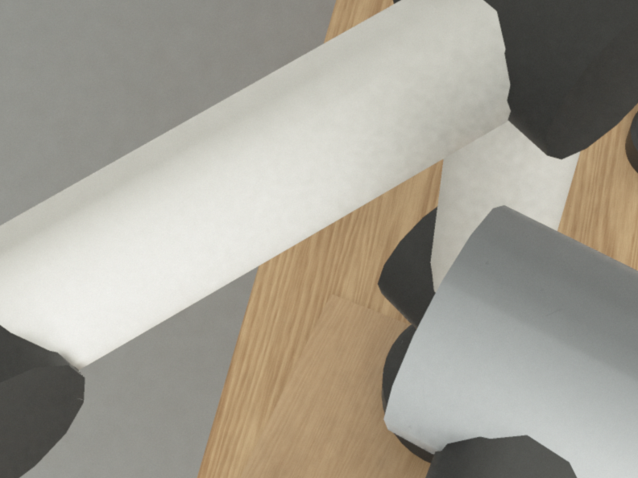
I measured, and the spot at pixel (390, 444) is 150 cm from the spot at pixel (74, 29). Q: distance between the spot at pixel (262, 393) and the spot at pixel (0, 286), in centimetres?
About 56.2 cm
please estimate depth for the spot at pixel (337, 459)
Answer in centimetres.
About 114.7 cm
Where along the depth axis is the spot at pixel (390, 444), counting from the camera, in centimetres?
About 115.3 cm
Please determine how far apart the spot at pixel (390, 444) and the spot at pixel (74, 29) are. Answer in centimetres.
150 cm
